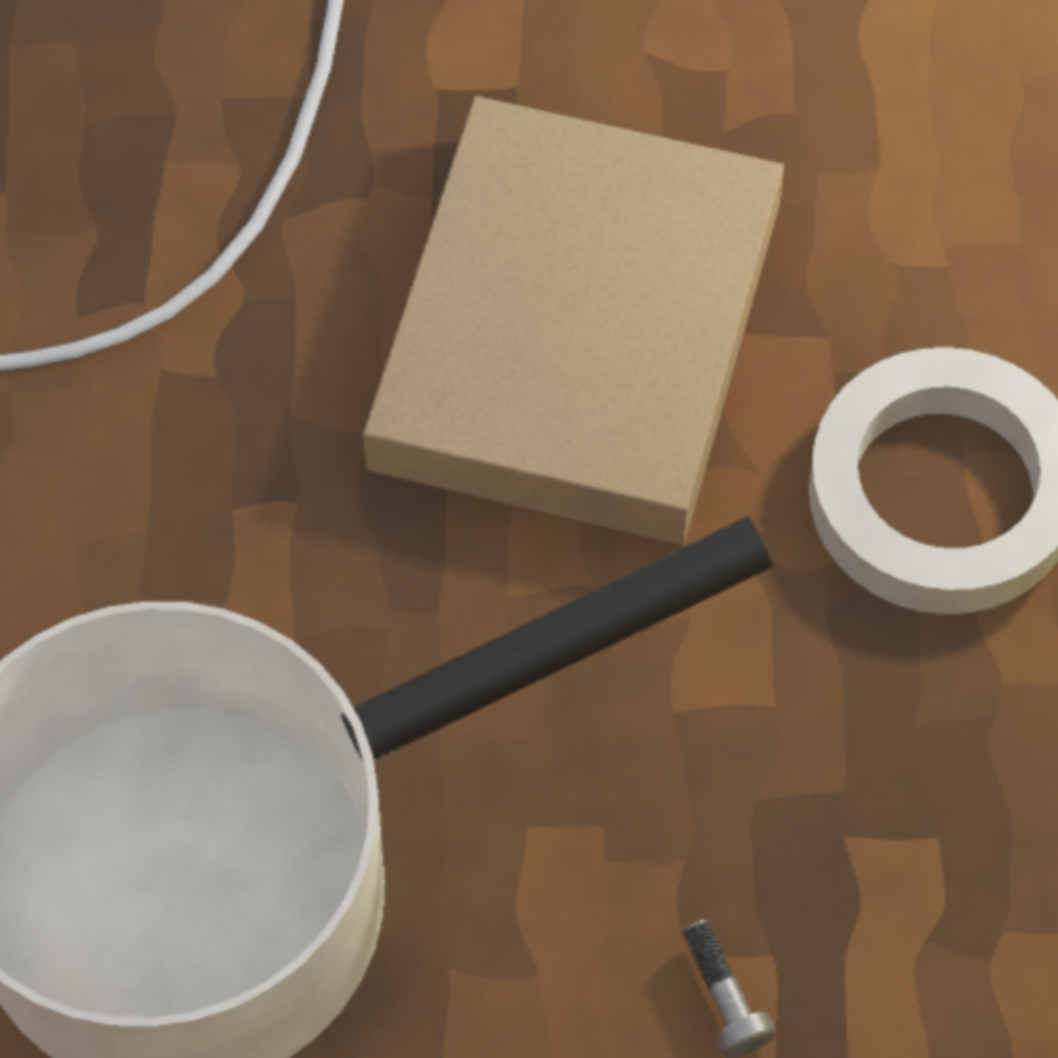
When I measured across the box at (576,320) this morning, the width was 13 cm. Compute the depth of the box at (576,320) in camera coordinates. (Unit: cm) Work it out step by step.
Physical size ≈ 13.0 cm (from the question)
Edge pixels: (417, 273), (735, 362)
Size in pixels = √((735 - 417)² + (362 - 273)²) = 330 px
Focal length ≈ 3190 px
Depth = focal length × physical size / size in pixels = 3190 × 13.0 / 330 = 125.7 cm
